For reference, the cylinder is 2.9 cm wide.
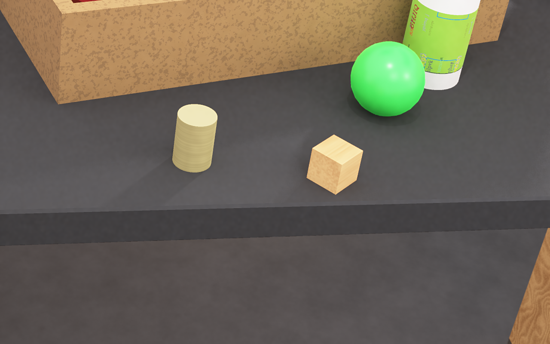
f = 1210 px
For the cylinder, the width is 2.9 cm.
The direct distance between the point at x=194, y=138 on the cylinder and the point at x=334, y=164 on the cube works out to 10.6 cm.
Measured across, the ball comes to 6 cm.
